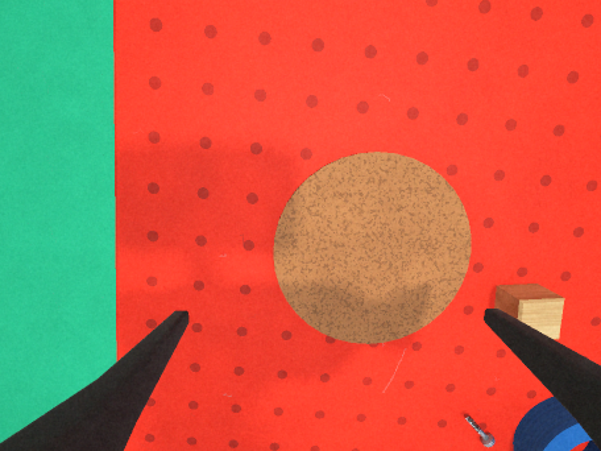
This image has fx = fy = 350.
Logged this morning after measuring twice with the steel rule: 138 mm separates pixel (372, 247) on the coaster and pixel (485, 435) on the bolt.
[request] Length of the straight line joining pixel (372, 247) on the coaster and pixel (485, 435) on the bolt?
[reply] 138 mm
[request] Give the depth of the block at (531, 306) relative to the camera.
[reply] 172 mm
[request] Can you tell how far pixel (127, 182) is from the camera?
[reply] 178 mm
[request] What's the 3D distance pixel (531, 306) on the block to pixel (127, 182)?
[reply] 210 mm
